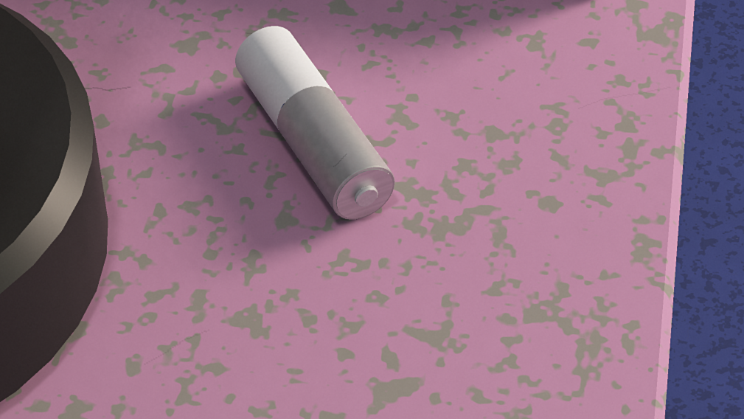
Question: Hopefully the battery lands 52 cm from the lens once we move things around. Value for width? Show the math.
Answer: Distance: about 46.7 cm
Edge pixels: (286, 141), (340, 103)
Size in the image = sqrt((340 - 286)^2 + (141 - 103)^2) = 66 px
Focal length: about 2220 px
Actual size = distance * size in the image / focal length = 46.7 * 66 / 2220 = 1.4 cm
